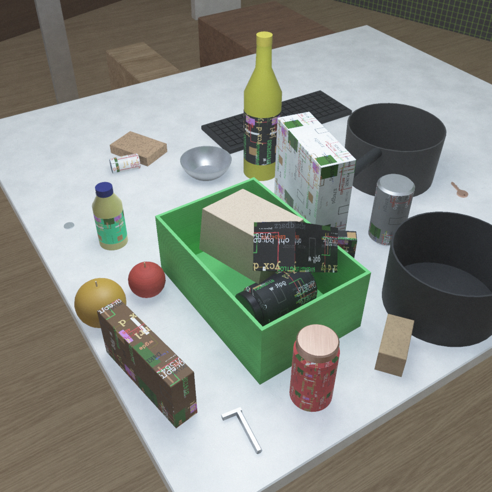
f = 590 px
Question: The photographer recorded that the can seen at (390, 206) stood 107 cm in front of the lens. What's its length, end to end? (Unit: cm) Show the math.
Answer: Distance from the camera = 107.0 cm (as stated)
Edge pixels: (382, 244), (398, 174)
Apparent span = √((398 − 382)² + (244 − 174)²) = 72 px
Actual span = distance from the camera × apparent span ÷ focal length = 107.0 × 72 ÷ 590 = 13.1 cm
